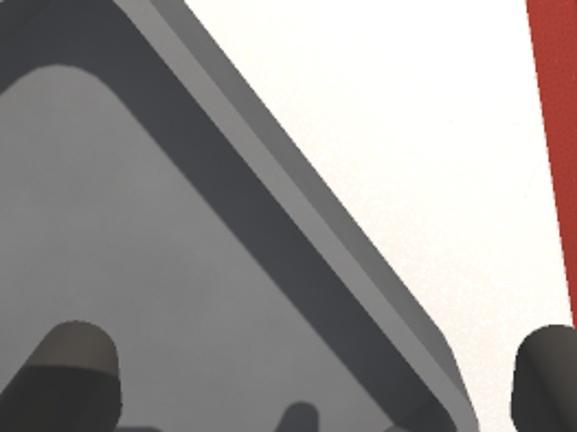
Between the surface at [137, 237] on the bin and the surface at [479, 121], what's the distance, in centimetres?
13.5 centimetres.
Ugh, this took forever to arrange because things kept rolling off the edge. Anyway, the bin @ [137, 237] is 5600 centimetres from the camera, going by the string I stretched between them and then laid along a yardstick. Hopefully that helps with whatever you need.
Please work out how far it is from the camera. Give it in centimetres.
Roughly 28.6 centimetres. The 5600 centimetres figure must have the wrong number or unit.
